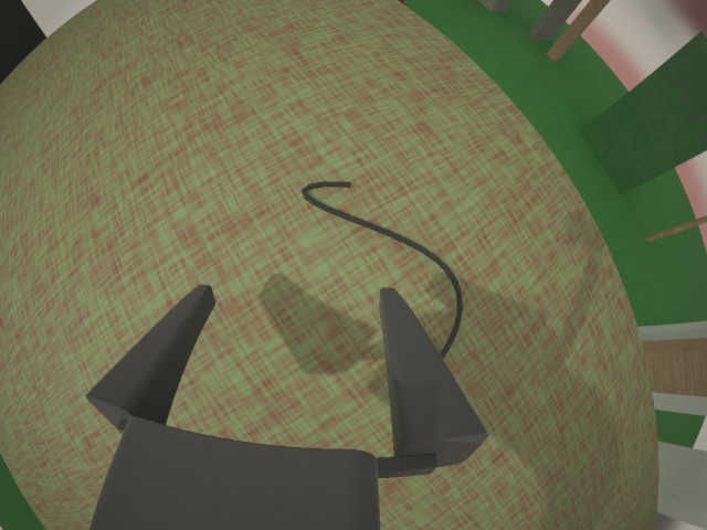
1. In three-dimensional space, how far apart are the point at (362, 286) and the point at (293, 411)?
10.9 centimeters
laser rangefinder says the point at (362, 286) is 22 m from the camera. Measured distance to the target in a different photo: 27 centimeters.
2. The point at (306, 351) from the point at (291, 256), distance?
7.2 centimeters
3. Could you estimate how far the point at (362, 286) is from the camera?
It looks closer to 21.5 centimeters, so I'd double-check that 22 m.
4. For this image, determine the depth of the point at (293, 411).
19.1 centimeters
